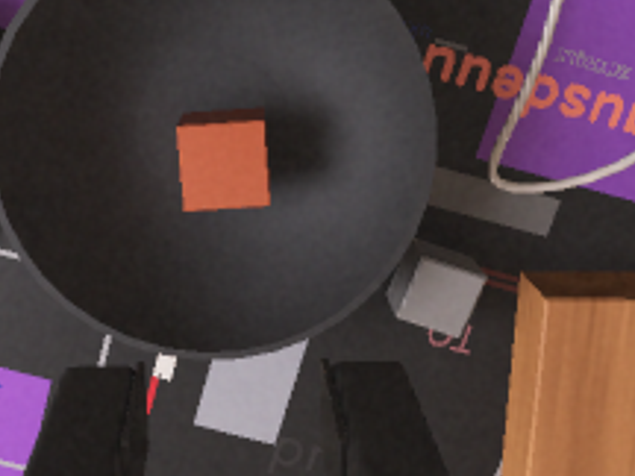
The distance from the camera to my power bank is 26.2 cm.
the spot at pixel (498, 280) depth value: 33.6 cm
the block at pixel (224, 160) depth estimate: 27.8 cm
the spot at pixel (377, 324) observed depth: 33.8 cm
